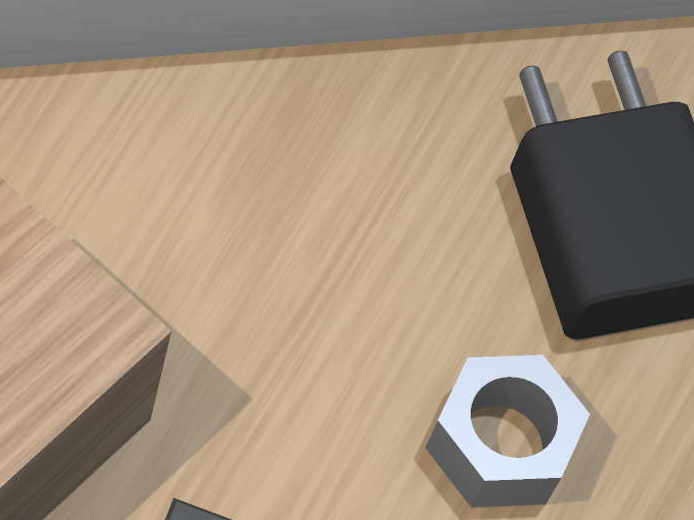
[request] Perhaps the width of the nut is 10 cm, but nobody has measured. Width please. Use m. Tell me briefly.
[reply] Around 0.025 metres across.
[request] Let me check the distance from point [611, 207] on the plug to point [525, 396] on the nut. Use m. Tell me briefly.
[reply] About 0.041 metres apart.
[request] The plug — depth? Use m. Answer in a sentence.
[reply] The camera is 0.566 metres from the plug.
